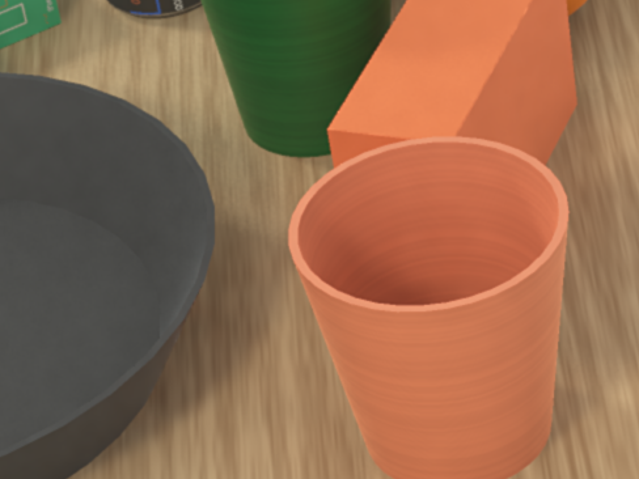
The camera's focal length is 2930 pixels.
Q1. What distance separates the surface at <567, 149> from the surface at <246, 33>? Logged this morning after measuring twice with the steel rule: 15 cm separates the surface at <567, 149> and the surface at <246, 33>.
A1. 15 cm

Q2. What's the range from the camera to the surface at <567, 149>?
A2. 128.1 cm

